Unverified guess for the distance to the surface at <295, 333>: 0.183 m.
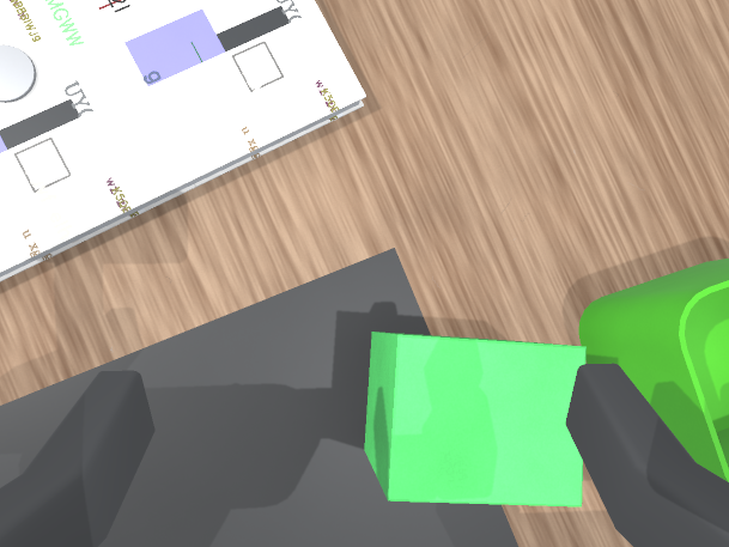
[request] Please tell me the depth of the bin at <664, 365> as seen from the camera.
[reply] 0.203 m
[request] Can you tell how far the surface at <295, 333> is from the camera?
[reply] 0.248 m
